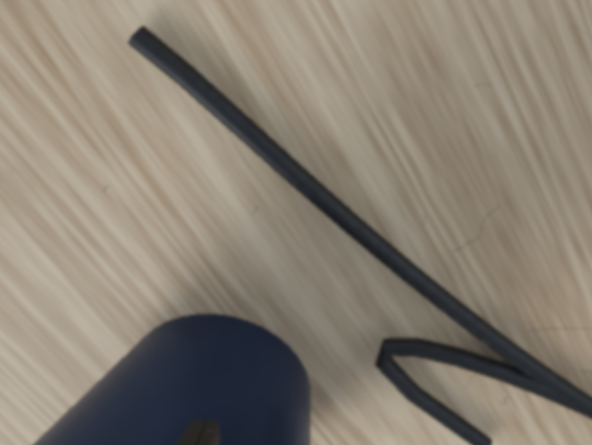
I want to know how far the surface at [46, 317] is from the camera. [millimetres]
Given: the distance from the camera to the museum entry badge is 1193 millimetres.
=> About 204 millimetres.
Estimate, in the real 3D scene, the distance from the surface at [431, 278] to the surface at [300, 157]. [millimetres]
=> About 53 millimetres.
